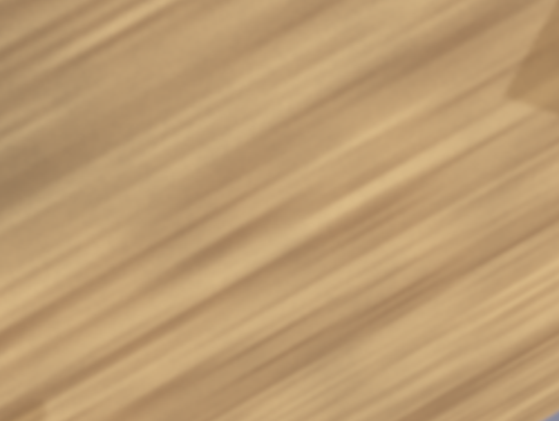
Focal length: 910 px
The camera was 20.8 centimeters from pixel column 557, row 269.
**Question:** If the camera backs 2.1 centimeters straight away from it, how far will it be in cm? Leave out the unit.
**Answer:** 22.9

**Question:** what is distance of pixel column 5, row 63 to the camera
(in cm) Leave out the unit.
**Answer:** 13.1

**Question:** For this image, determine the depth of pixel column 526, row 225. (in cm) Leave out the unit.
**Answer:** 19.6

